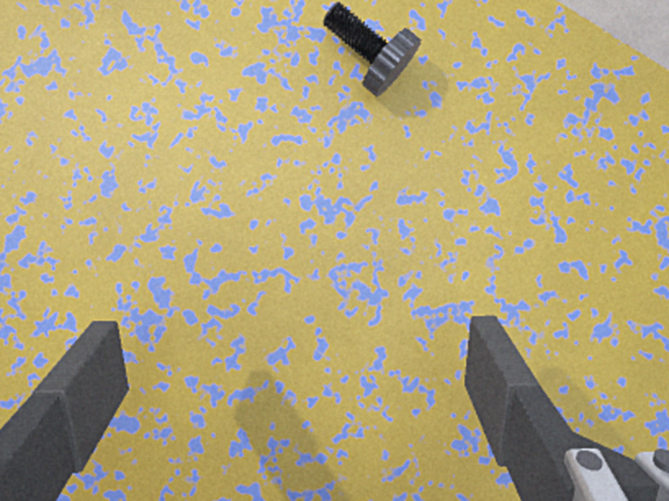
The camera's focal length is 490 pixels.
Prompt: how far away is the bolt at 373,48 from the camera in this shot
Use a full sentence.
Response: The z-distance from the camera to the bolt at 373,48 is 19.3 centimeters.

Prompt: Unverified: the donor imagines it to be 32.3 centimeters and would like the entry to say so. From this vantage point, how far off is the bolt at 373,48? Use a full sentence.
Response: The camera is separated from the bolt at 373,48 by 19.3 centimeters.

